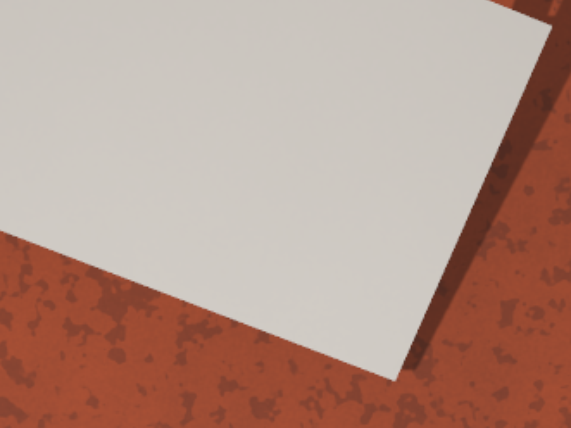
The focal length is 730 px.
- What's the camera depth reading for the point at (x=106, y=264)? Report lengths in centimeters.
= 8.6
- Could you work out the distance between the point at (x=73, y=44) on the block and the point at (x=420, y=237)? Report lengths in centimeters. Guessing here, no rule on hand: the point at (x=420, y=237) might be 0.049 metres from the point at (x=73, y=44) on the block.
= 4.7
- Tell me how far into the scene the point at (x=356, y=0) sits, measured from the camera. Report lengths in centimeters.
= 8.3
